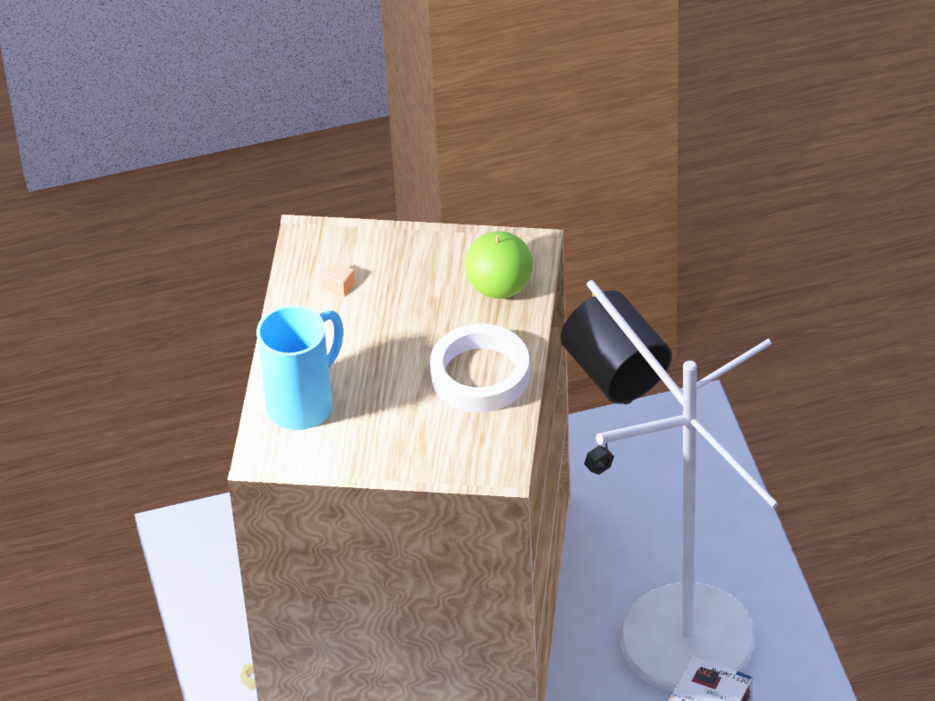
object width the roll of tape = 0.1 m
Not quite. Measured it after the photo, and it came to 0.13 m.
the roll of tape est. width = 0.13 m
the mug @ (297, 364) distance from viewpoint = 4.75 m
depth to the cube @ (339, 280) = 4.99 m
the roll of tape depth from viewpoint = 4.84 m
